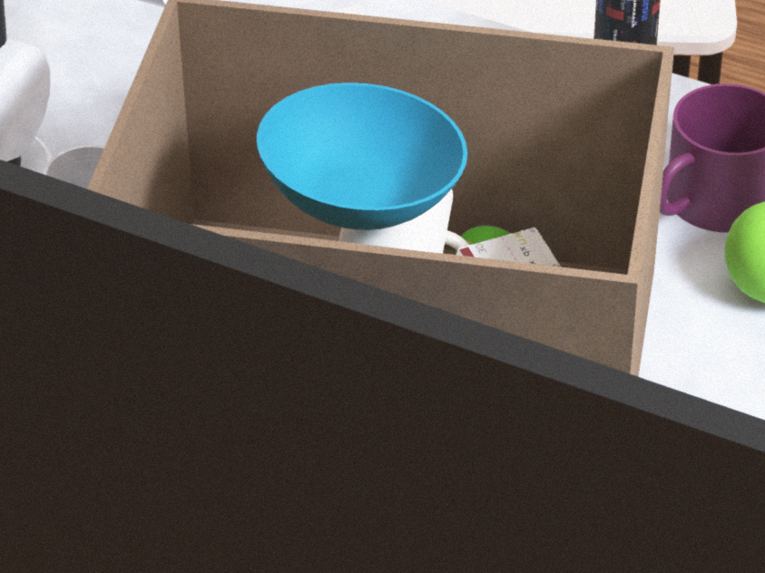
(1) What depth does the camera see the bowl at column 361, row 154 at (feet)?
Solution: 5.9 feet.
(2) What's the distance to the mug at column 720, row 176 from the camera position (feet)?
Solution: 6.3 feet.
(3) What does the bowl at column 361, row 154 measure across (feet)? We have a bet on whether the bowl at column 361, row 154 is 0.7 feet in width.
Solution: 0.5 feet.
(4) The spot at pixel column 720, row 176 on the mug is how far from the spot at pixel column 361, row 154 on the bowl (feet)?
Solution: 1 foot.
